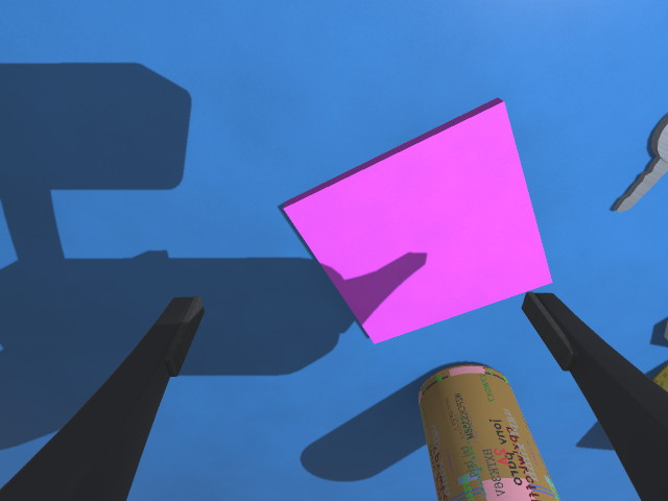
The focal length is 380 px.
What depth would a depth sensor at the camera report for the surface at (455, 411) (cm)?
19.1 cm.
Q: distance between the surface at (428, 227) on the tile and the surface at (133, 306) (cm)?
15.2 cm.
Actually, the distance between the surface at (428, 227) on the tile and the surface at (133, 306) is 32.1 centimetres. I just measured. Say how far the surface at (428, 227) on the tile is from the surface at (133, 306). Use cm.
32.1 cm.
